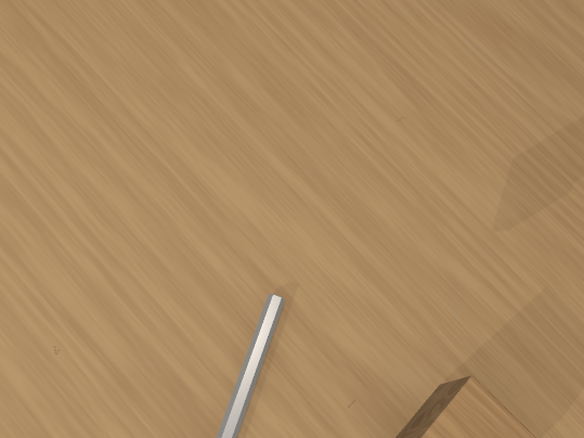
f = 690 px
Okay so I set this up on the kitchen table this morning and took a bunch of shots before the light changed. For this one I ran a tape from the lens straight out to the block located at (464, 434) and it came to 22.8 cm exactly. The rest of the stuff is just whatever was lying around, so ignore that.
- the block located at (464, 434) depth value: 22.8 cm
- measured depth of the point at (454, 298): 28 cm
